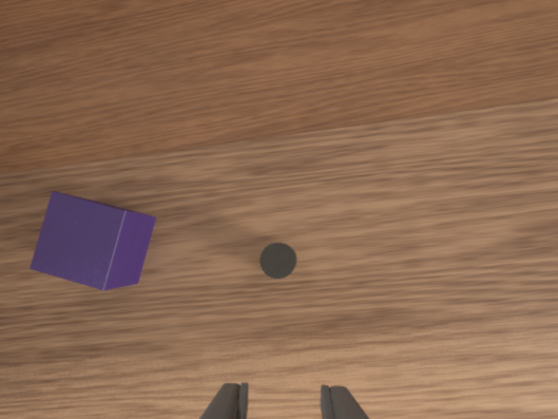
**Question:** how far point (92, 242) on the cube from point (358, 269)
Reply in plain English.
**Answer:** Measured in 3D, the distance from point (92, 242) on the cube to point (358, 269) is 152 millimetres.

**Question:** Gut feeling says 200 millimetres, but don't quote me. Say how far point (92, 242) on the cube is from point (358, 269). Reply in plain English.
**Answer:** The 3D distance between point (92, 242) on the cube and point (358, 269) comes to 152 millimetres.

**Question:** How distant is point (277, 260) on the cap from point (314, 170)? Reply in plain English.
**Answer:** The 3D distance between point (277, 260) on the cap and point (314, 170) comes to 65 millimetres.

